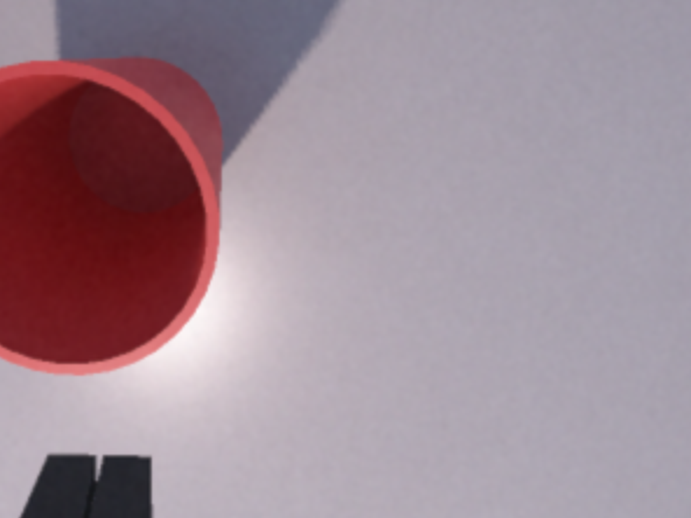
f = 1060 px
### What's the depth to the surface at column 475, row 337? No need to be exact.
Looks like 37 cm.

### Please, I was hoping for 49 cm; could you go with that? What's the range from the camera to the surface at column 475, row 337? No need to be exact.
Estimated at 37 cm.

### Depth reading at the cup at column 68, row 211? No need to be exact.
About 33 cm from the camera.

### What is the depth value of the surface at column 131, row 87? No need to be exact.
Somewhere near 24 cm.

